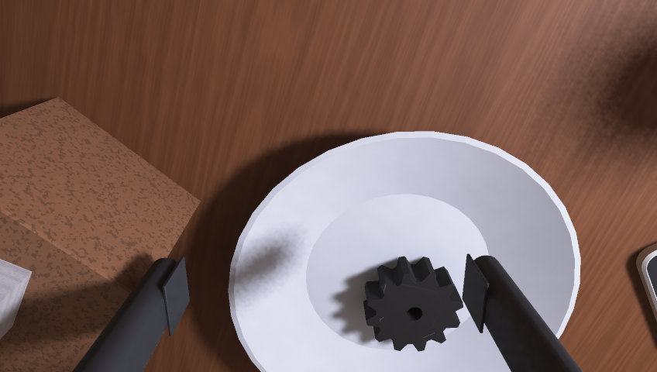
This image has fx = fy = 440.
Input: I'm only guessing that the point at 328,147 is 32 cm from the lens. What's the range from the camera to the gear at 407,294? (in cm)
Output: 25 cm
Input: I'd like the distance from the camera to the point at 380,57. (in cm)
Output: 22 cm
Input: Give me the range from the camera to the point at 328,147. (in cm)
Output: 24 cm
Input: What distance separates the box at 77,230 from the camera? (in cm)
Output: 17 cm
